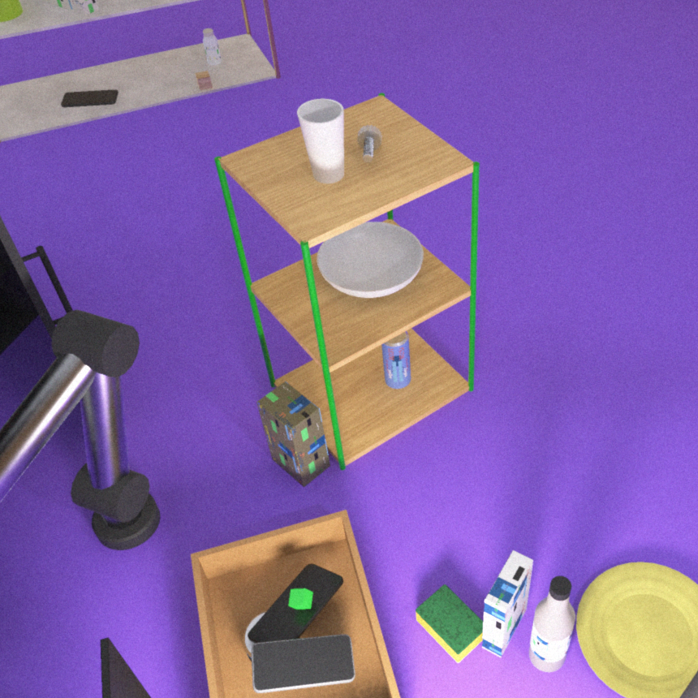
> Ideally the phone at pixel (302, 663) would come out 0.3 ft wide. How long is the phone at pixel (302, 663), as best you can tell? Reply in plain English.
Approximately 0.5 ft.
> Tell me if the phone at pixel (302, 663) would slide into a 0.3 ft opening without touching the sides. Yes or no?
Yes.
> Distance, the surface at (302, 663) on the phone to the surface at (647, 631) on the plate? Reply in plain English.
It comes to 1.8 ft.
